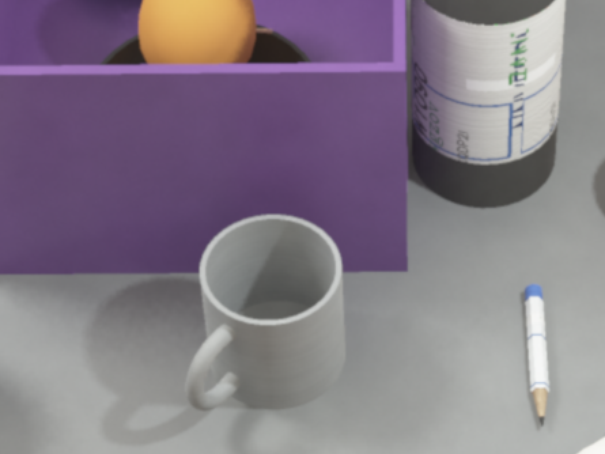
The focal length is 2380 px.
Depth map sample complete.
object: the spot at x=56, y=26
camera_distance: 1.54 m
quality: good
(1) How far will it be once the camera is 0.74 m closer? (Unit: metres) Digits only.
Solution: 0.8
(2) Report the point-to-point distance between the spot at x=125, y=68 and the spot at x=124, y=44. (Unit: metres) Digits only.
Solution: 0.21
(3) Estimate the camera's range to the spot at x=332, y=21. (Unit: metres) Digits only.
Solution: 1.53
